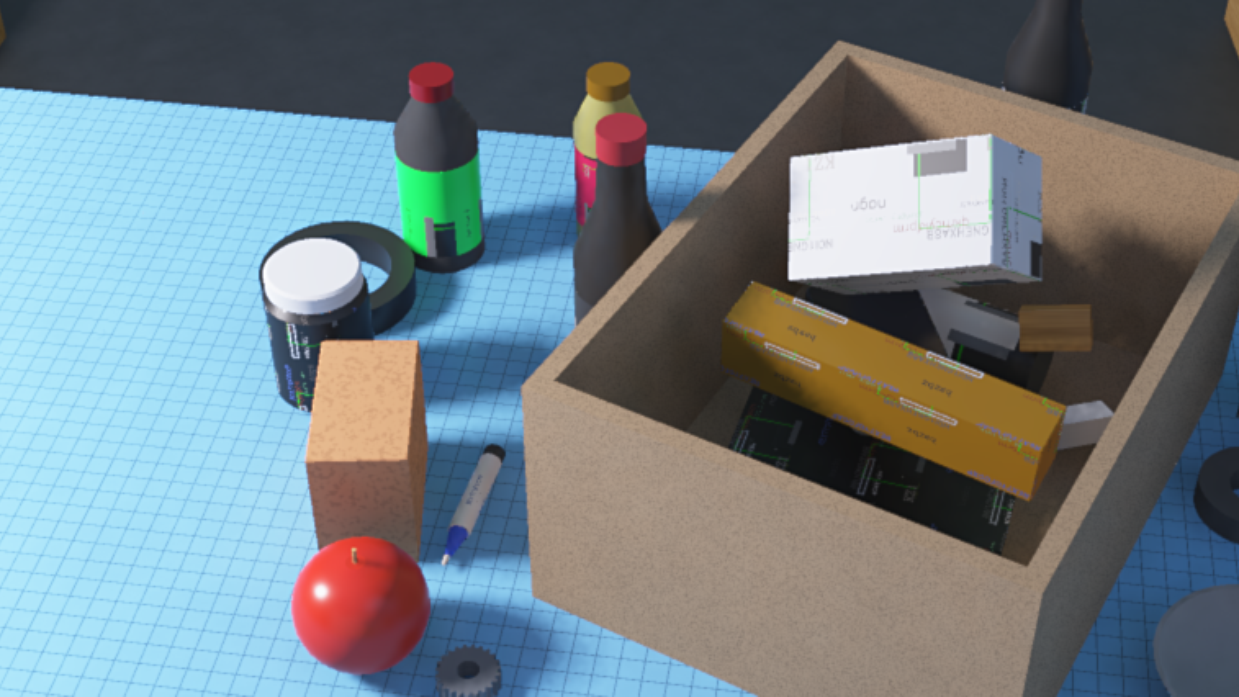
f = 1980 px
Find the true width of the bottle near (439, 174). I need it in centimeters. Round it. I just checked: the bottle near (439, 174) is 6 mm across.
About 6 centimetres, going by the photo. Is 6 mm a typo?
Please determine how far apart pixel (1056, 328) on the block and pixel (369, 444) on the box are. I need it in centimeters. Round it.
44 centimetres
